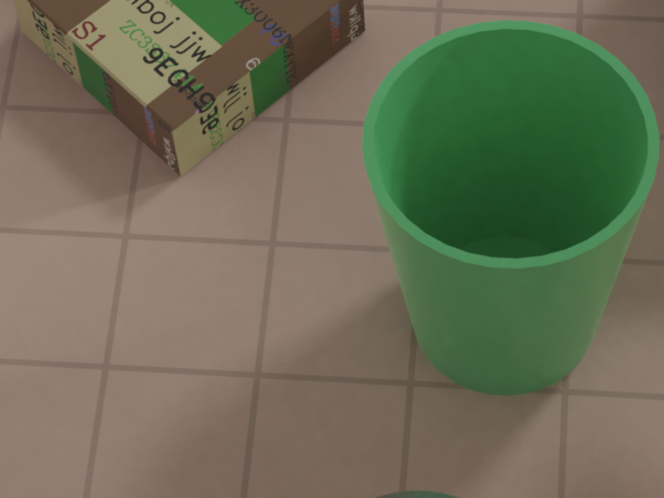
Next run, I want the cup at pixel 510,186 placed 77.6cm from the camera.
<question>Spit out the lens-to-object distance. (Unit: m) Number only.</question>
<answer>0.7</answer>
